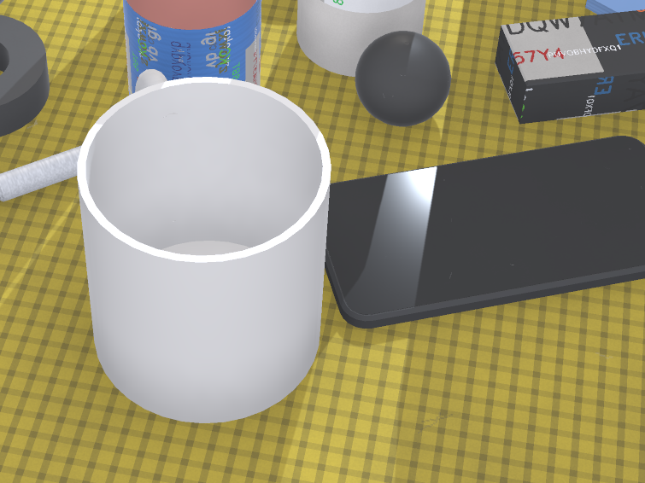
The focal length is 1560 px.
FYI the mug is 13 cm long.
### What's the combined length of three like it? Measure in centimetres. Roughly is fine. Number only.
39

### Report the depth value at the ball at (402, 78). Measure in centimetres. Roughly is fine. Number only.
67

